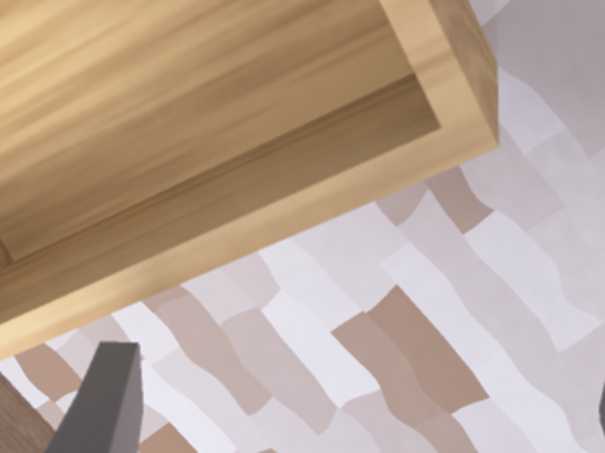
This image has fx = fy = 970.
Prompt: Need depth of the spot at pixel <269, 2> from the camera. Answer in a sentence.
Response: Seen from the camera, the spot at pixel <269, 2> lies at a depth of 0.194 metres.

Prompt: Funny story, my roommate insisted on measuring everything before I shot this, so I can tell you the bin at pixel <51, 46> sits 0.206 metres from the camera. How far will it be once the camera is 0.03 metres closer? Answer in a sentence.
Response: That comes to 0.176 metres.

